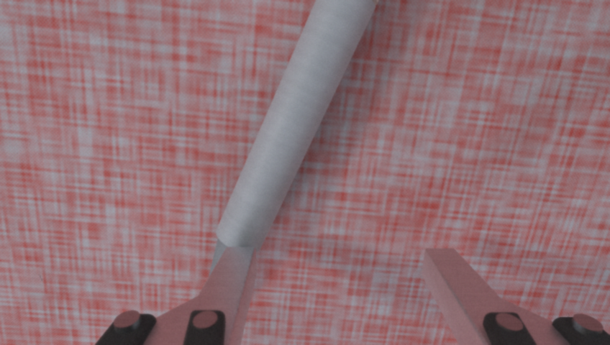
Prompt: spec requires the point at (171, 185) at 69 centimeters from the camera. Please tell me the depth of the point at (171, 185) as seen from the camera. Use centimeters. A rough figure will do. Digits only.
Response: 11

